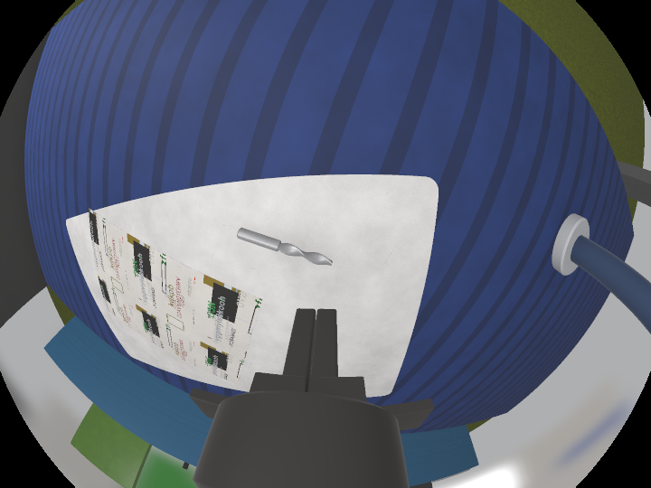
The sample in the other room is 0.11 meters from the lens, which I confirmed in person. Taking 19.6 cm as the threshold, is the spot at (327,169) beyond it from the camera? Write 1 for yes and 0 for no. 0
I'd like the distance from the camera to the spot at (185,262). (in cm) 19.8 cm
